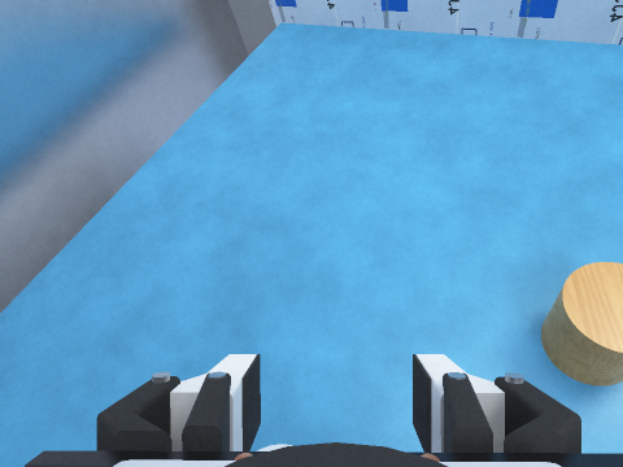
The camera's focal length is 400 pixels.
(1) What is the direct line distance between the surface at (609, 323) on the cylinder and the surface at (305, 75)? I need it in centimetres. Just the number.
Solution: 47.6
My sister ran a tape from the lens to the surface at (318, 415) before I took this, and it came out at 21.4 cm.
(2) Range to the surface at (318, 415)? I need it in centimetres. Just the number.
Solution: 21.4
